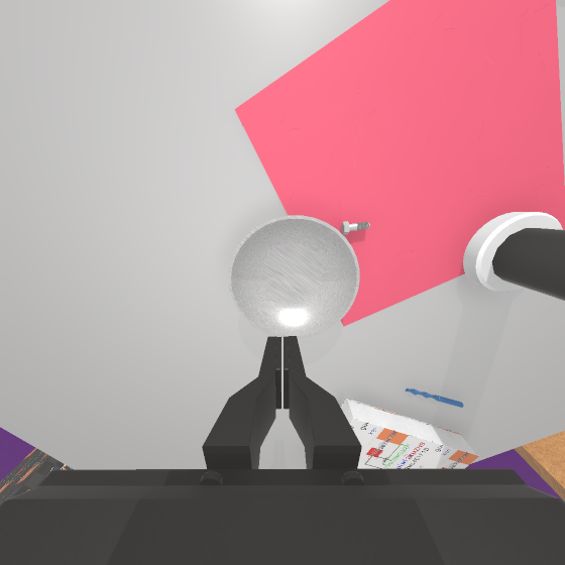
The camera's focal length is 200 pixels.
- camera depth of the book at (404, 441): 30.6 centimetres
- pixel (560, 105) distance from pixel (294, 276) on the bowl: 30.3 centimetres
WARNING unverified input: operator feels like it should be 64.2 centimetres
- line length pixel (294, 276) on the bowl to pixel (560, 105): 30.3 centimetres
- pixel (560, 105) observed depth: 18.8 centimetres
